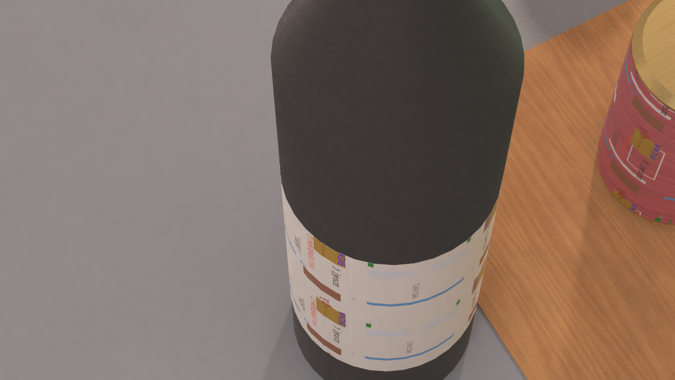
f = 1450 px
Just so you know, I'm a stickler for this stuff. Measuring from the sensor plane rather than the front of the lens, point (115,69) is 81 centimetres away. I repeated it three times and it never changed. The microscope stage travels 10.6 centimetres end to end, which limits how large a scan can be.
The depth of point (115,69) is 81 centimetres.
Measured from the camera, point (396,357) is 66.6 centimetres away.
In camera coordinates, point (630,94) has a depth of 69.3 centimetres.
